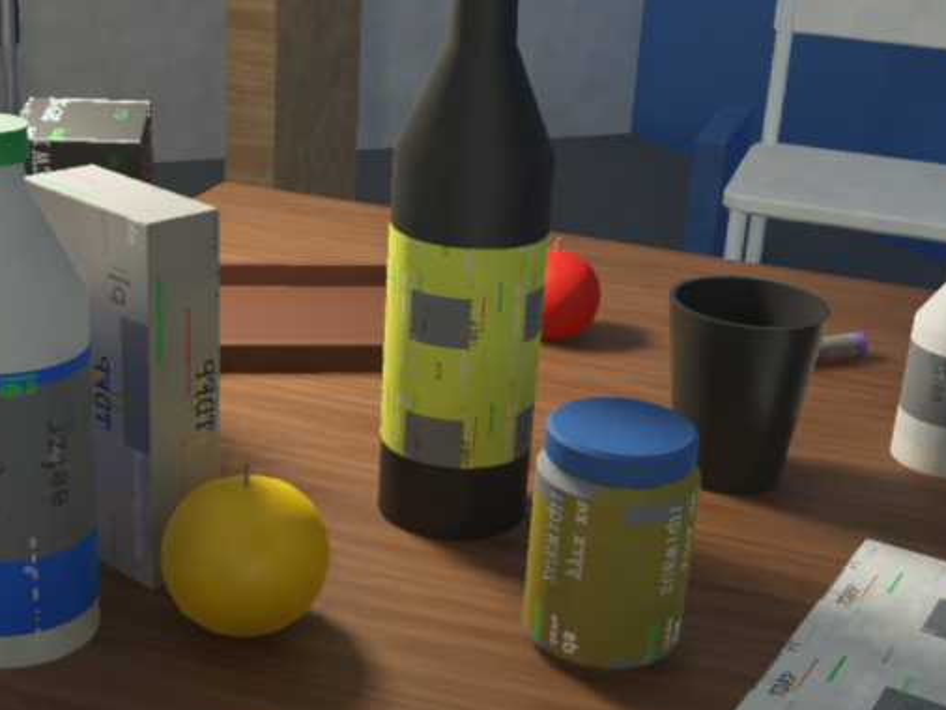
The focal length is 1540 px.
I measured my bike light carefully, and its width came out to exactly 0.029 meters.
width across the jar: 0.066 meters
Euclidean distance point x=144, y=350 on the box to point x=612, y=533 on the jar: 0.211 meters
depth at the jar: 0.628 meters
